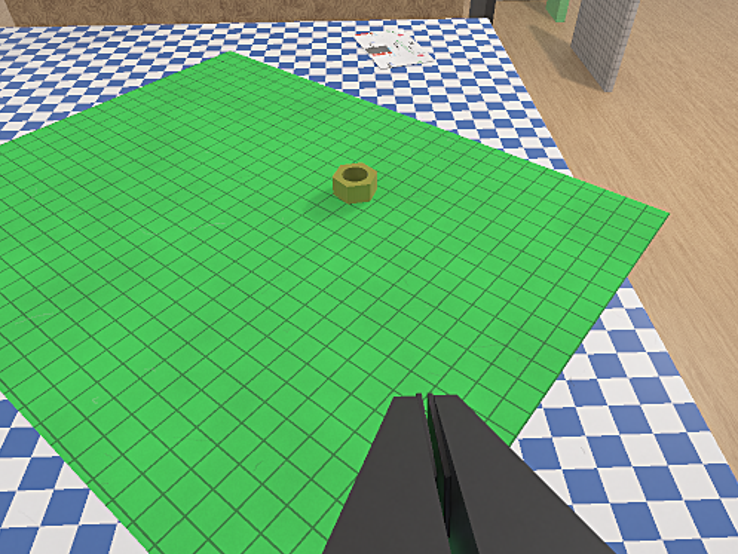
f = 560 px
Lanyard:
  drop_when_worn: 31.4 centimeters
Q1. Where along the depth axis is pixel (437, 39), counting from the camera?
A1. 56.1 centimeters

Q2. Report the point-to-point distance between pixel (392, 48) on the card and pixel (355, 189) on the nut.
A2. 25.3 centimeters

